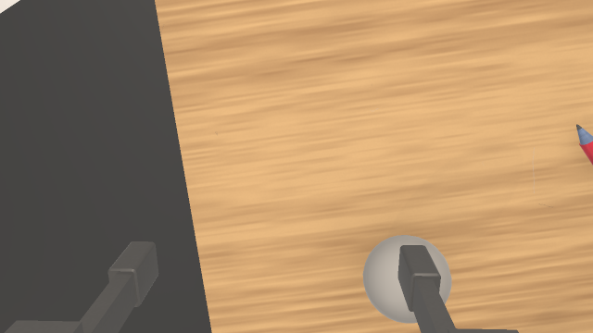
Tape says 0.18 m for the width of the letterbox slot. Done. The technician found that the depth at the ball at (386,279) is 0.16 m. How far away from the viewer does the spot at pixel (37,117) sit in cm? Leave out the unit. 18.3
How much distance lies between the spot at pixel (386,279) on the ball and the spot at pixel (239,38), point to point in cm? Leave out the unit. 10.9
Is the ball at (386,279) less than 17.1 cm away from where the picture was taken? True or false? True.
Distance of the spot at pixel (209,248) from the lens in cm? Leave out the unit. 19
